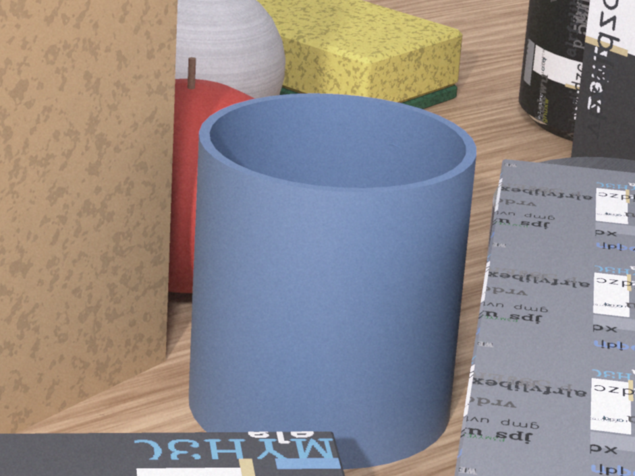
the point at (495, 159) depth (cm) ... 78.2
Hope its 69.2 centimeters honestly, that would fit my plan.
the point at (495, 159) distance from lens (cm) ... 78.2
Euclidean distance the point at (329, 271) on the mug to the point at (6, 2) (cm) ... 11.2
